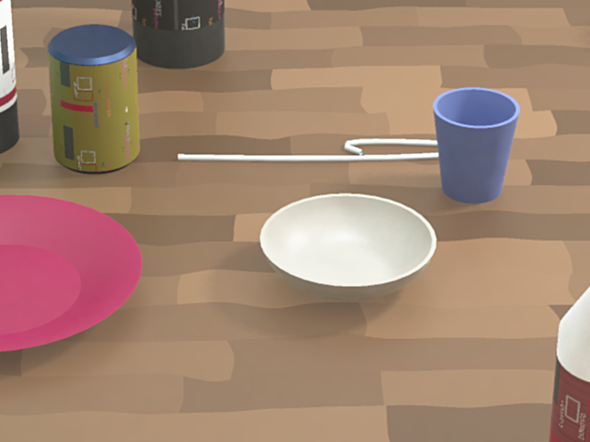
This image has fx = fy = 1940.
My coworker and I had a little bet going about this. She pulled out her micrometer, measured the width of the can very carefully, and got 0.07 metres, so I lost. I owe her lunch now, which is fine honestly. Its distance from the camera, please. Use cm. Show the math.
Physical size = 7.0 cm, as given
Opposite edges: (51, 101), (137, 97)
Apparent size = sqrt((137 - 51)^2 + (101 - 97)^2) = 86 px
Depth = focal length * physical size / apparent size = 1940 * 7.0 / 86 = 157.9 cm
